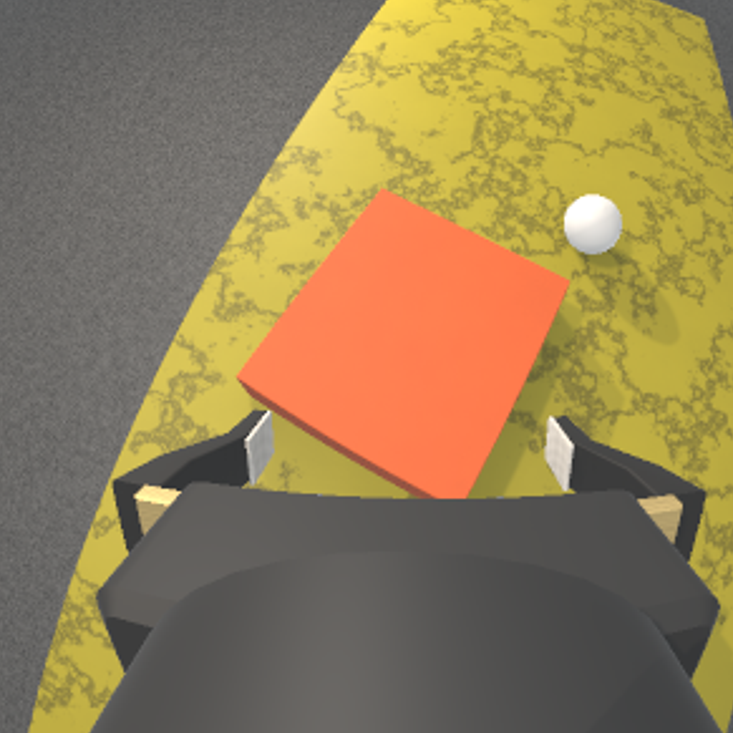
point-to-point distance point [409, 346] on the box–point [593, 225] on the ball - 0.2 metres
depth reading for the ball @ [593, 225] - 0.41 metres
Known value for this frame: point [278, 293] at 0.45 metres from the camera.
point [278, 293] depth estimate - 0.45 metres
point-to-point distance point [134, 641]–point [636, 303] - 0.49 metres
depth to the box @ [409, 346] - 0.38 metres
